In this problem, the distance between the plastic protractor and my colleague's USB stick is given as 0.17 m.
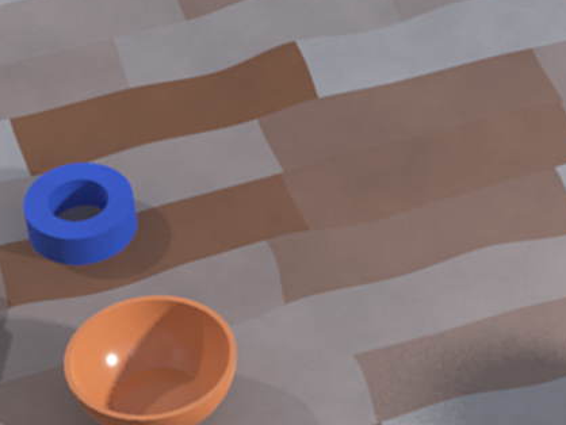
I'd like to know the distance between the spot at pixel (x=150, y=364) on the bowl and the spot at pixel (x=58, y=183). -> Around 0.13 m.
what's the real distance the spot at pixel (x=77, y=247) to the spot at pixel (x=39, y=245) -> Around 0.02 m.
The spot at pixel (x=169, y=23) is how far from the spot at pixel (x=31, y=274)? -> Around 0.2 m.
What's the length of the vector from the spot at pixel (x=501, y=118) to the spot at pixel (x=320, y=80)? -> Around 0.1 m.
